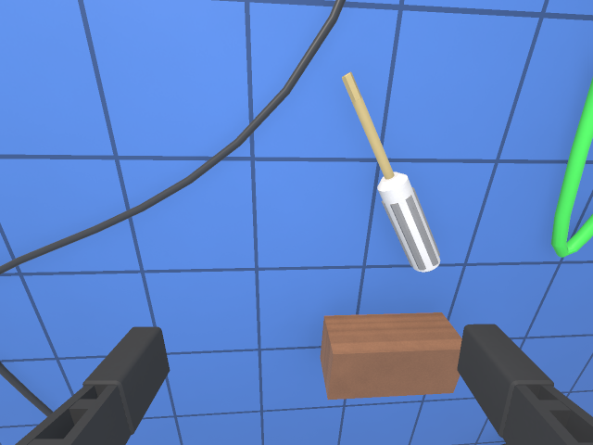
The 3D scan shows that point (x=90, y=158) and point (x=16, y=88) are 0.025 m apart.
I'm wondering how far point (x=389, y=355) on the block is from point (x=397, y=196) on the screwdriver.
around 0.062 m
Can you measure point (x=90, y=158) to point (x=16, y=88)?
0.025 m
